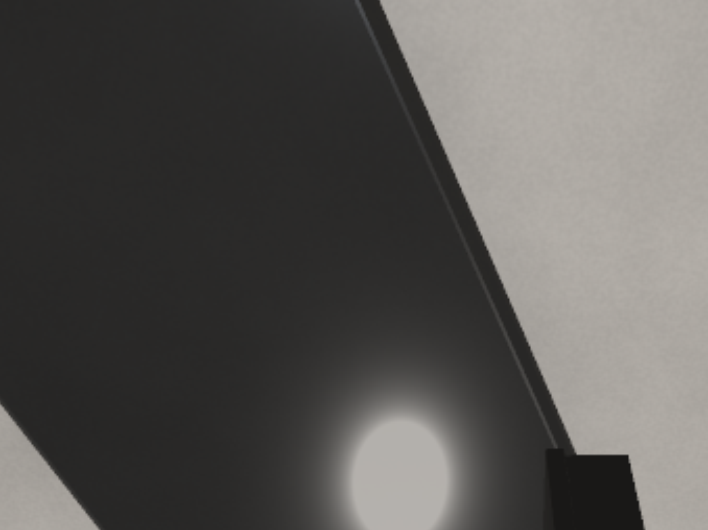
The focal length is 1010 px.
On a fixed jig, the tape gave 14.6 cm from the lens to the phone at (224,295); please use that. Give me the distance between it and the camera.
14.6 cm.
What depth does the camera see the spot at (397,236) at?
14 cm.
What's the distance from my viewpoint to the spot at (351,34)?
12.8 cm.
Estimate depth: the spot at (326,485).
16.1 cm.
